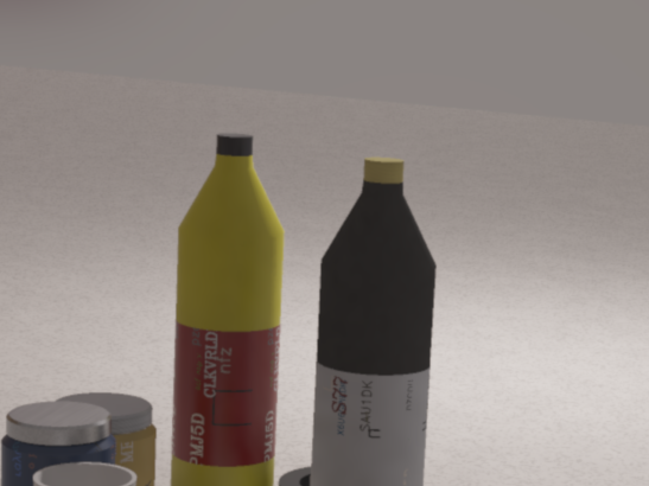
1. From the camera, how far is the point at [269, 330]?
Along the camera's viewing axis, the point at [269, 330] is 137 cm out.
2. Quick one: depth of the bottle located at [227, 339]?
The depth of the bottle located at [227, 339] is 136 cm.
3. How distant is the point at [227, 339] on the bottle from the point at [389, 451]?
From the point at [227, 339] on the bottle to the point at [389, 451] it is 19 cm.
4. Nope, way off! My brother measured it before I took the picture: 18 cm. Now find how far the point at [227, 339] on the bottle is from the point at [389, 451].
Measured point to point, the point at [227, 339] on the bottle and the point at [389, 451] are 18 cm apart.
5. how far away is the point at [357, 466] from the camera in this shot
The range from the camera to the point at [357, 466] is 116 cm.
